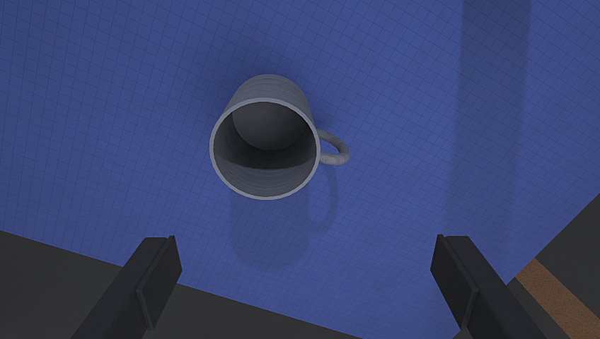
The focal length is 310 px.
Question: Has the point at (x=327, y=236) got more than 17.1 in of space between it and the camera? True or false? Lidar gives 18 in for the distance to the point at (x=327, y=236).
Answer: true

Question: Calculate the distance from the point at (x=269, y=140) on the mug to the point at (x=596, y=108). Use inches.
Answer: around 16.1 in

